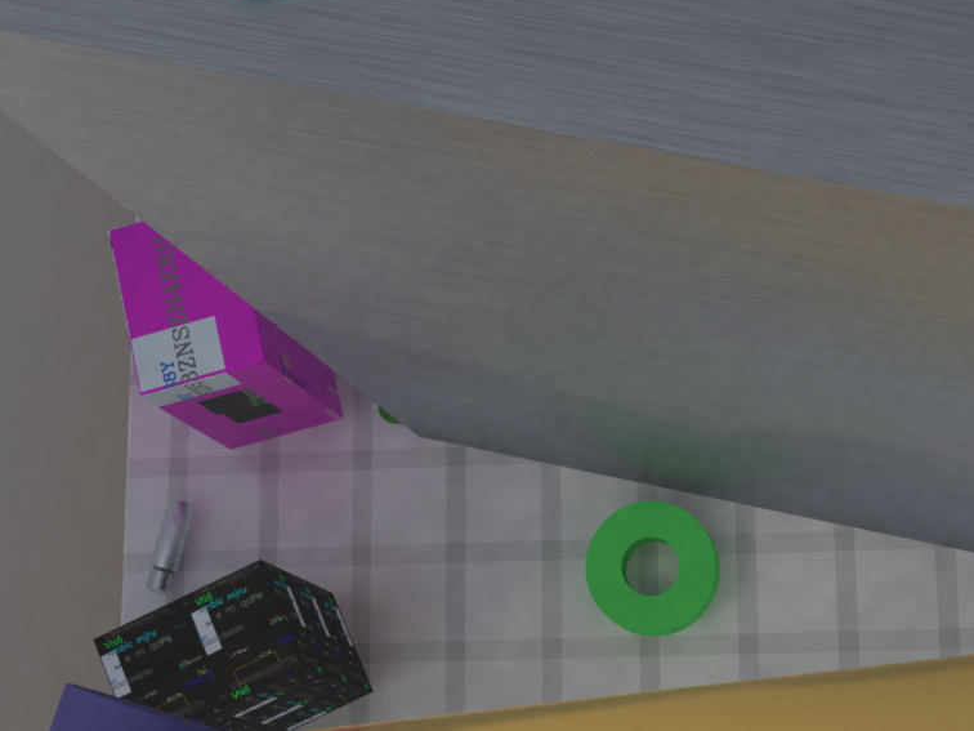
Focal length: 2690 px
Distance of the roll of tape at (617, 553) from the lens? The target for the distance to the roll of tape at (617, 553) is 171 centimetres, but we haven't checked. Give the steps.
True span ≈ 7.4 cm
Edges: (604, 521), (700, 617)
Apparent span = √((700 - 604)² + (617 - 521)²) = 136 px
Distance from the camera = focal length · true span / apparent span = 2690 · 7.4 / 136 = 146.4 cm
